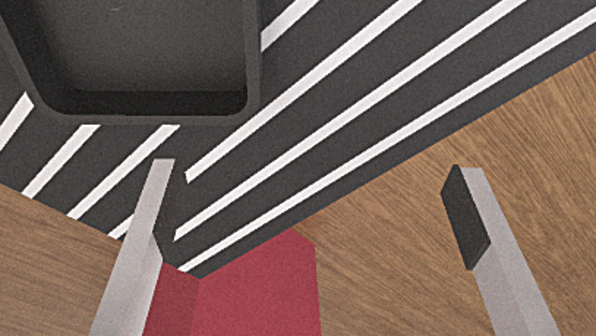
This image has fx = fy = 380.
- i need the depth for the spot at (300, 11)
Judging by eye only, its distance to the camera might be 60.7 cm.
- It's roughly 18.5 cm from the lens.
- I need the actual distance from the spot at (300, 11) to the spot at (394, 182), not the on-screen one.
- approx 151.9 cm
